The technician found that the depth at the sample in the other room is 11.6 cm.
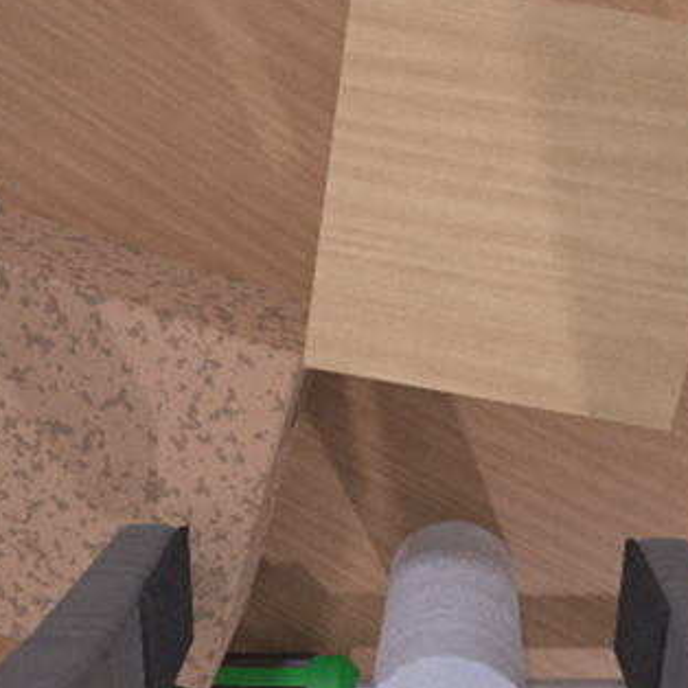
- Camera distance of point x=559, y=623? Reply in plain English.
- The range from the camera to point x=559, y=623 is 17.7 cm.
